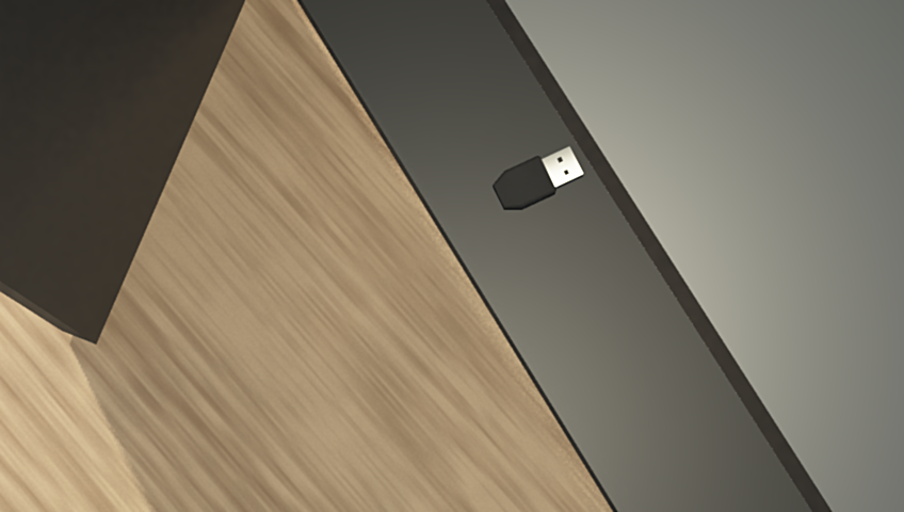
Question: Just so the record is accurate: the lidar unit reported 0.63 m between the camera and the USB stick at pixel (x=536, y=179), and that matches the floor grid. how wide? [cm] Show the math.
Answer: Depth ≈ 63.0 cm (given)
Edges: (529, 160), (546, 198)
Apparent span = √((546 - 529)² + (198 - 160)²) = 42 px
Focal length ≈ 1710 px
Real span = depth × apparent span / focal length = 63.0 × 42 / 1710 = 1.5 cm
